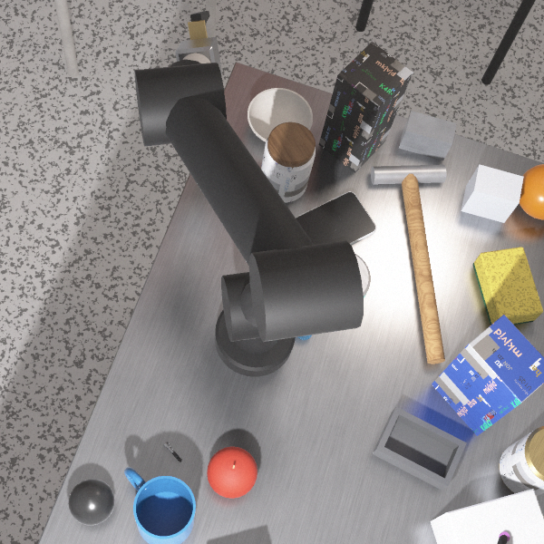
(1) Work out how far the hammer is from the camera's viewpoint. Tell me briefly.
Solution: The camera sees the hammer at a depth of 135.7 cm.
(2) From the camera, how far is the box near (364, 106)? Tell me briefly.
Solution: Along the camera's viewing axis, the box near (364, 106) is 127.1 cm out.
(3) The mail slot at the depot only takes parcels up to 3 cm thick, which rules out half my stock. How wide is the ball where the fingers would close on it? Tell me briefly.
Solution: The physical width of the ball comes out to 5.4 cm.
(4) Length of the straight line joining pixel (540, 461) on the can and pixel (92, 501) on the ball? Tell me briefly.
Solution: Pixel (540, 461) on the can and pixel (92, 501) on the ball are 55.6 cm apart.
